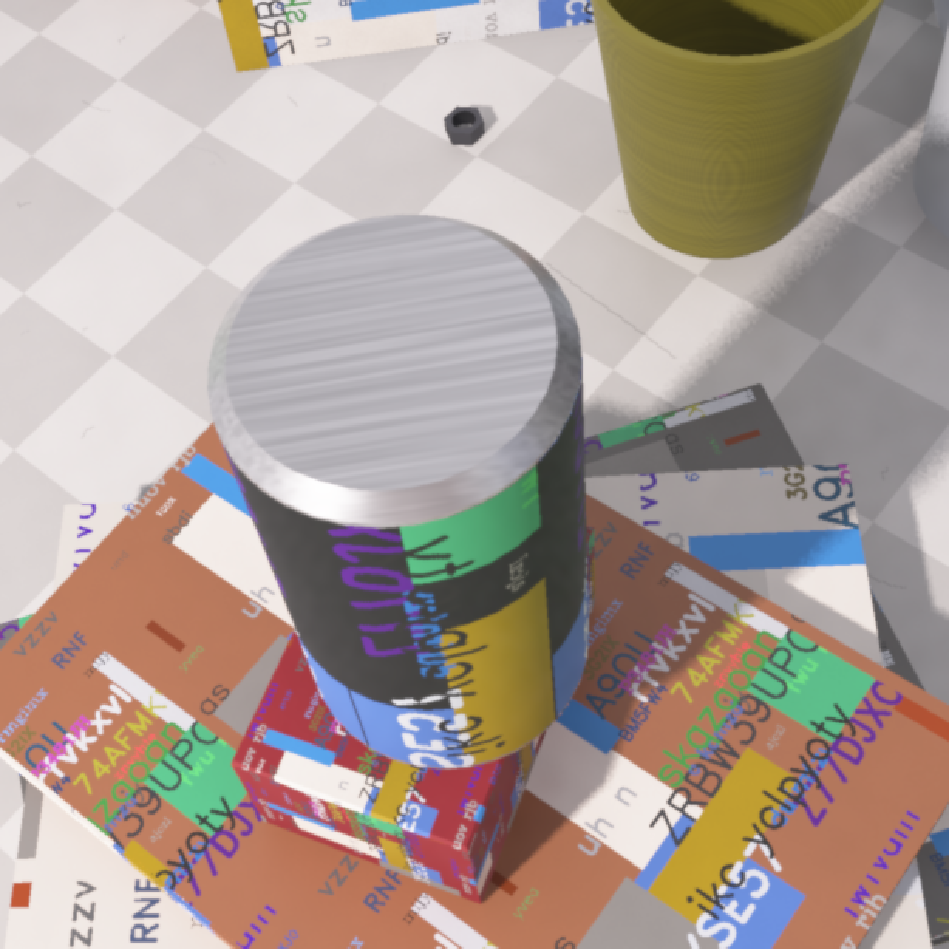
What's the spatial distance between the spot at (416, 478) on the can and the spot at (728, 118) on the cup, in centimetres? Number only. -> 24.1
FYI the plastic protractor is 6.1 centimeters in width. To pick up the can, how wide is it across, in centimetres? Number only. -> 6.4
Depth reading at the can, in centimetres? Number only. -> 25.4
